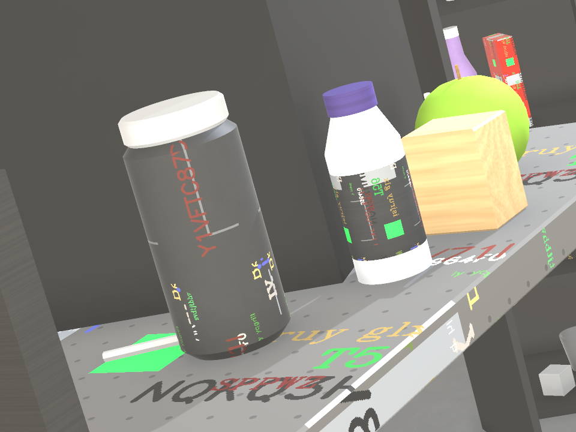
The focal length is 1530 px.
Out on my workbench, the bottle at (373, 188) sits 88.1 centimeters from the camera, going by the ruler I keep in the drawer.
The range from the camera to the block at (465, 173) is 93.8 centimeters.
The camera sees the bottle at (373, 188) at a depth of 88.1 centimeters.
